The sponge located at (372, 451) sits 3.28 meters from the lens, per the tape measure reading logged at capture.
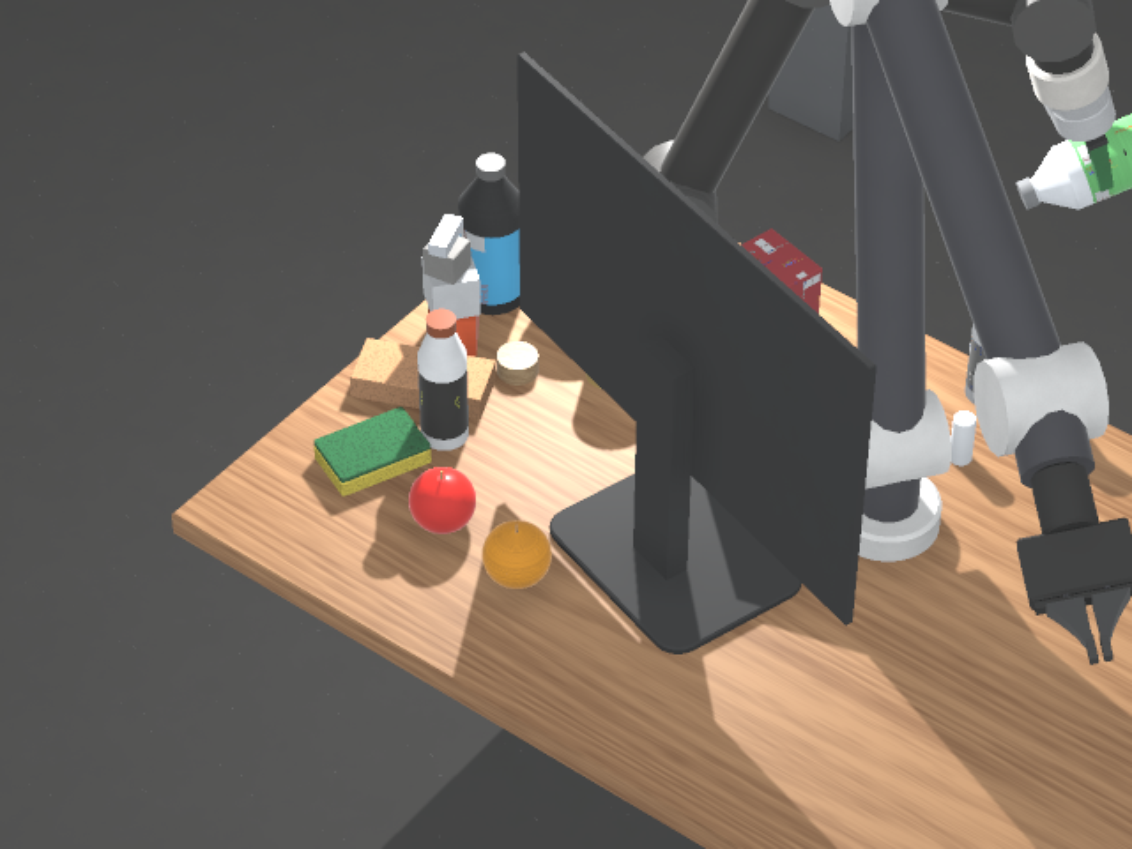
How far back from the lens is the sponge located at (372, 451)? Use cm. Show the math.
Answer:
Distance ~ 328.0 cm (your figure)
So the depth is 328.0 cm.
